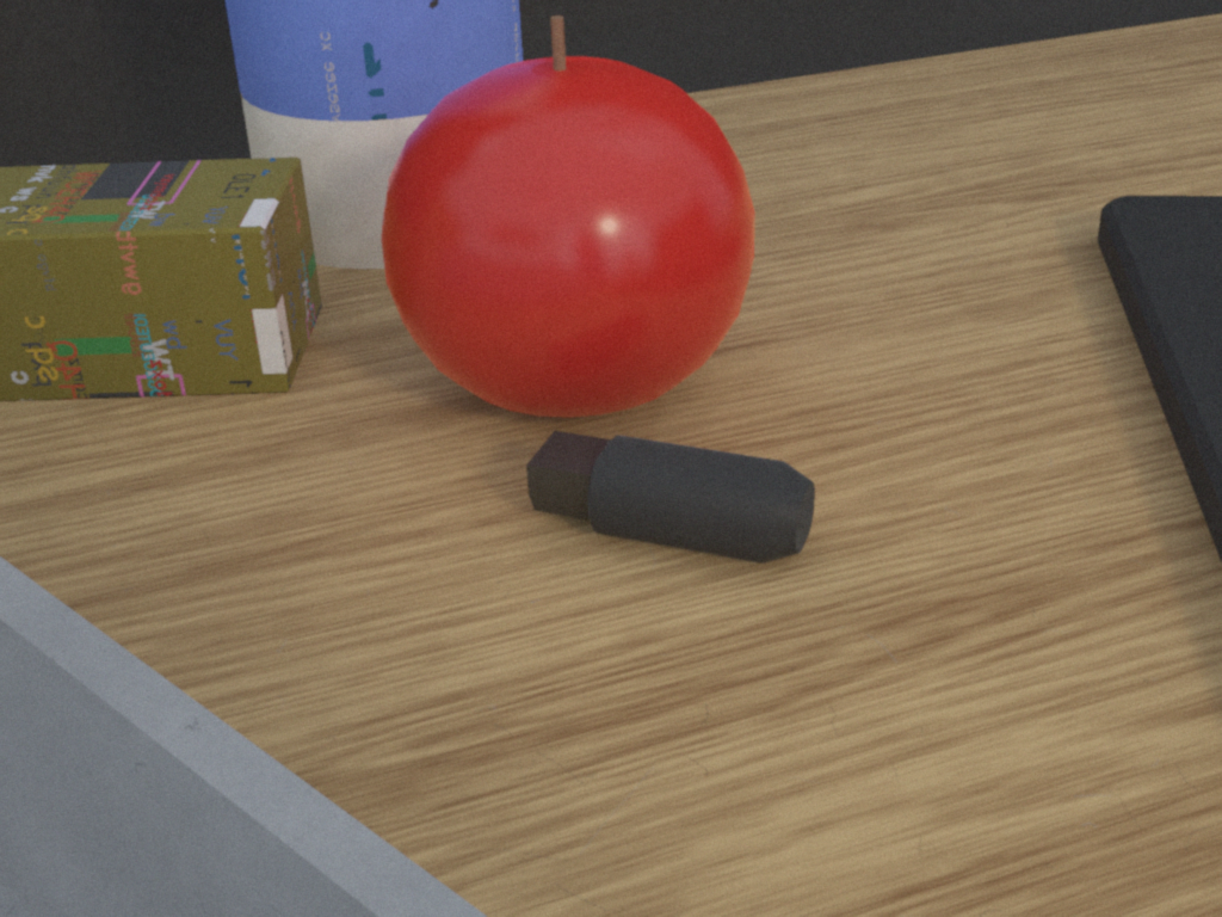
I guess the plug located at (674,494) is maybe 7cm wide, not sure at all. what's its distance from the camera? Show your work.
Actual size ≈ 1.9 cm
Endpoints: (660, 545), (677, 444)
Size in pixels = √((677 - 660)² + (545 - 444)²) = 102 px
Focal length ≈ 1530 px
Distance = focal length · actual size / size in pixels = 1530 · 1.9 / 102 = 28.5 cm
